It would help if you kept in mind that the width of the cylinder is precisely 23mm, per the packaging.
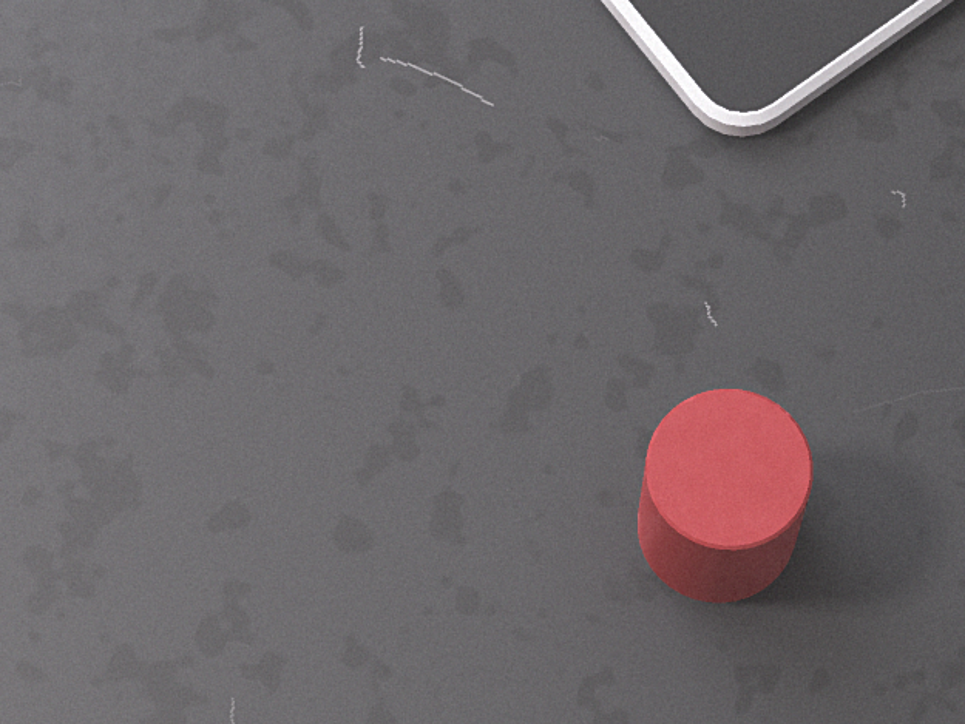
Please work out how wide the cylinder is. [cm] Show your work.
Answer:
Actual size = 2.3 cm (as stated)
So the width is 2.3 cm.
